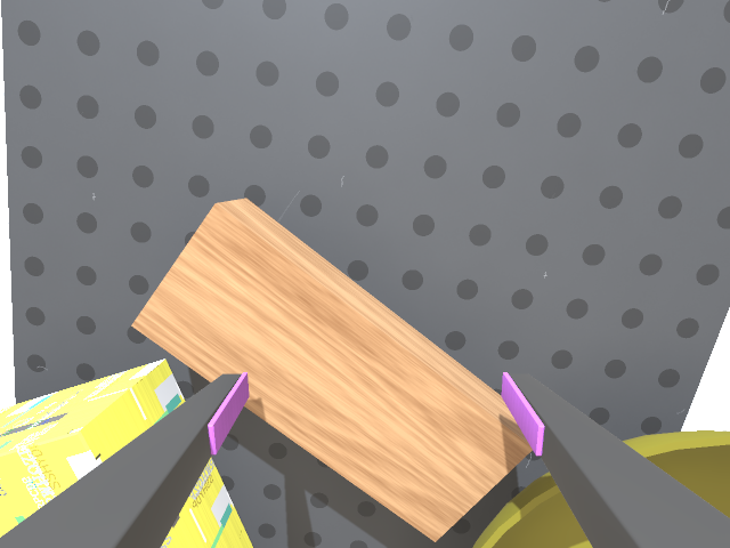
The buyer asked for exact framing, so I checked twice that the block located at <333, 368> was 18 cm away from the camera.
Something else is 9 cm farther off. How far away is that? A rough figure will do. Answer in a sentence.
It works out to 27 cm.

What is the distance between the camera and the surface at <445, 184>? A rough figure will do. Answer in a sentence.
The depth of the surface at <445, 184> is 20 cm.

